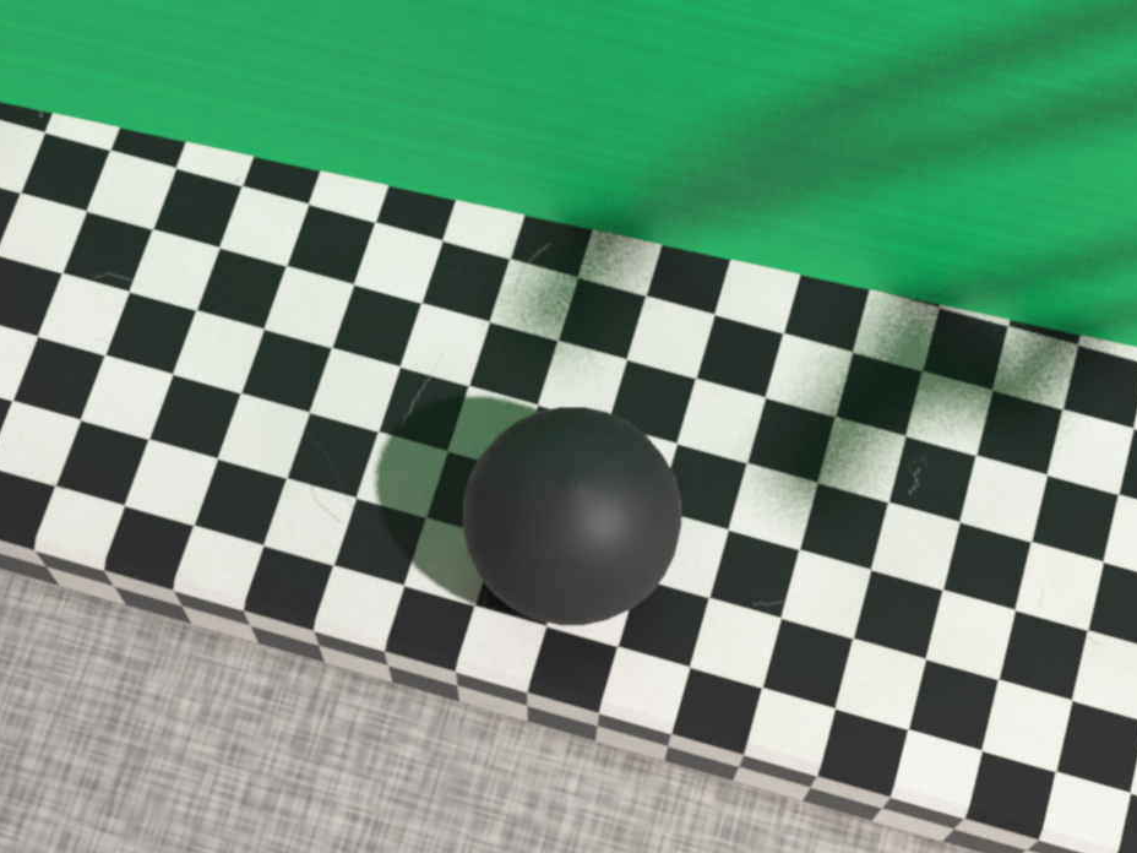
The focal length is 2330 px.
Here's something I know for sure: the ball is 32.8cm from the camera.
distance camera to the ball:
32.8cm
